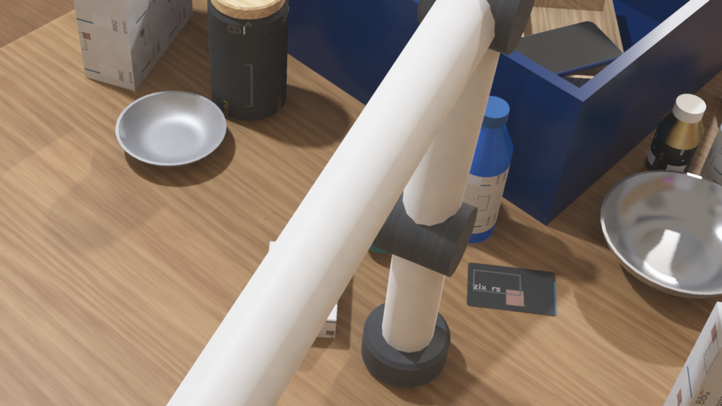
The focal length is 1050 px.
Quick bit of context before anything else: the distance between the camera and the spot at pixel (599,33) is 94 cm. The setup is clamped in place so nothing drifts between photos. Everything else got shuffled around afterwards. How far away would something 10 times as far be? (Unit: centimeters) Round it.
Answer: That comes to 940 cm.
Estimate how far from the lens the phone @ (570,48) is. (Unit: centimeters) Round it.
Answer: That's 92 cm.
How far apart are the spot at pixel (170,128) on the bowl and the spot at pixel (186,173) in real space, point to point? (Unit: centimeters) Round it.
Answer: 5 cm
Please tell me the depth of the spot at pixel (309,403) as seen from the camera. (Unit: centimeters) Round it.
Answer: 71 cm from the camera.
